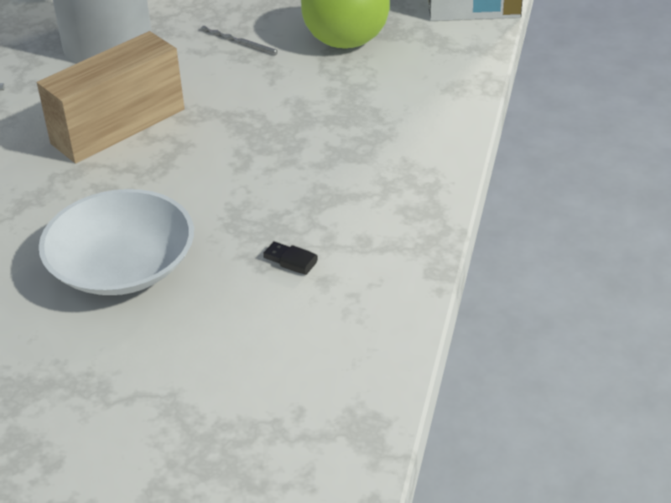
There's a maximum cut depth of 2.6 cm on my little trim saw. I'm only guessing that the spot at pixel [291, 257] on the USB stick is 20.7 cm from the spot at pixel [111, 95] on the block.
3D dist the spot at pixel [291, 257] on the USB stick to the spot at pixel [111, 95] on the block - 17.5 cm
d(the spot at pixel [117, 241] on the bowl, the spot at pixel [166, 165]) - 8.1 cm
